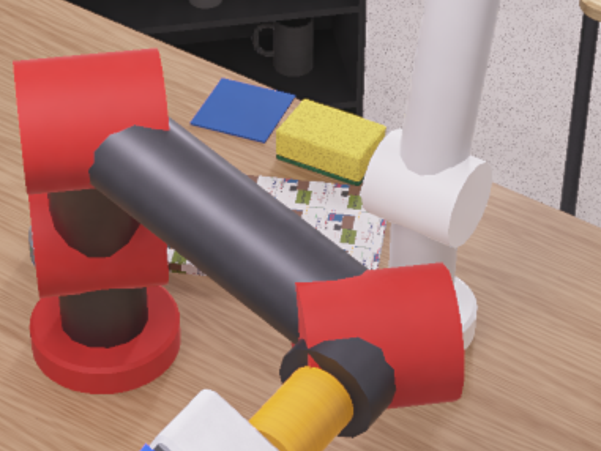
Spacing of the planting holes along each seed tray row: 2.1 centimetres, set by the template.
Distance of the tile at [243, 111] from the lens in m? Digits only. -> 2.21
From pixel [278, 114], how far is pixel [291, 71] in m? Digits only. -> 1.2
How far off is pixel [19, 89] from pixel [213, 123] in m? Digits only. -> 0.61
